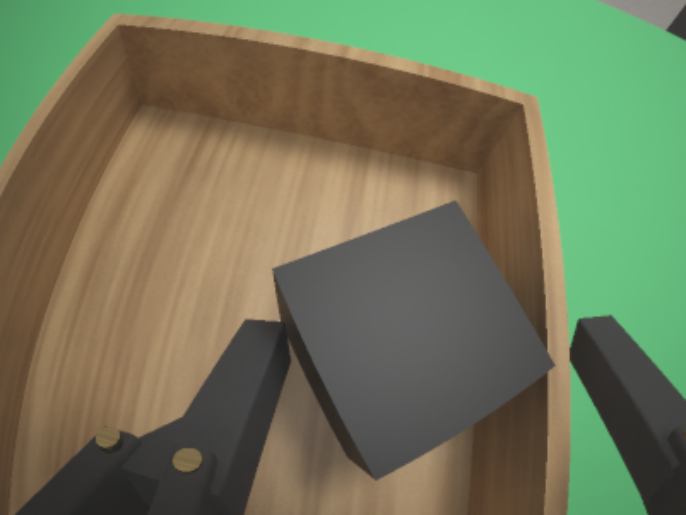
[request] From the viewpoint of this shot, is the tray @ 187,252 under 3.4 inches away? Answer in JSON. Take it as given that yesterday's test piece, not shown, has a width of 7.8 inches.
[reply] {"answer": false}
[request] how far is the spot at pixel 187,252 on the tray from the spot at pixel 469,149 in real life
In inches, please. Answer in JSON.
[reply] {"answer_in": 3.9}
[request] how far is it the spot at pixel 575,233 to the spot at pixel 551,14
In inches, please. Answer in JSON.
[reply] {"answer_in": 7.1}
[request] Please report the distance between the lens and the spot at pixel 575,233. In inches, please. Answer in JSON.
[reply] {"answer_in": 5.4}
